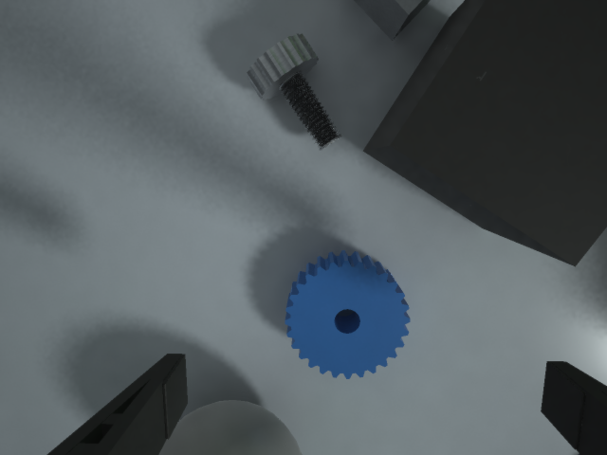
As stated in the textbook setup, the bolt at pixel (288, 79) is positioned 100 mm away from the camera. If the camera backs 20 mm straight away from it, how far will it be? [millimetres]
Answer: 120
